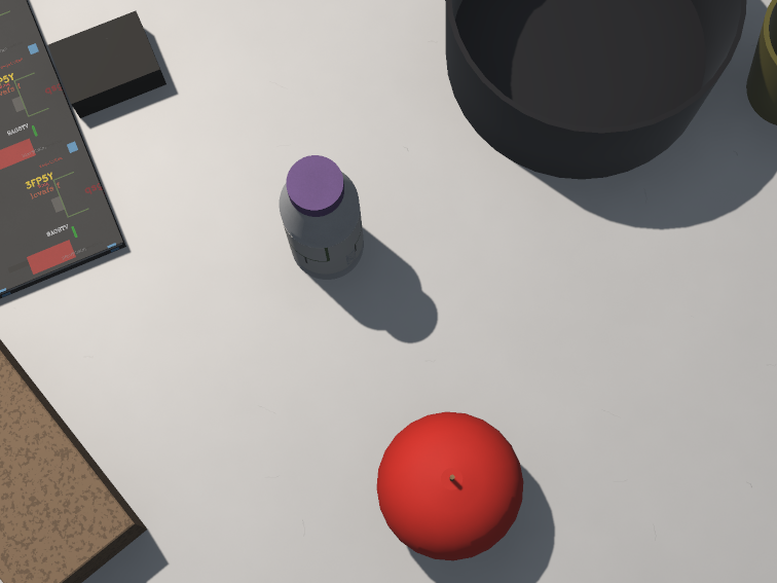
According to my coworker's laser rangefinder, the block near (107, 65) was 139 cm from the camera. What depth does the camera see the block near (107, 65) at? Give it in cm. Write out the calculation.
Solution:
Depth = 139.0 cm, as given
So the depth is 139.0 cm.
